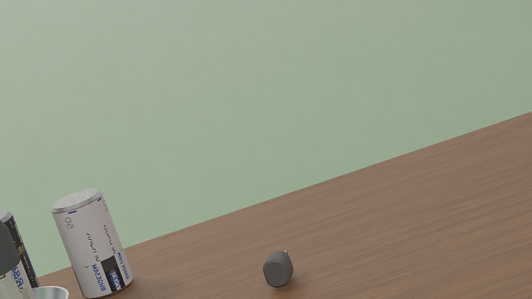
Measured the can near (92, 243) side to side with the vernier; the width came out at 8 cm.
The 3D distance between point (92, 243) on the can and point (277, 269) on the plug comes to 33 cm.
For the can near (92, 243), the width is 8 cm.
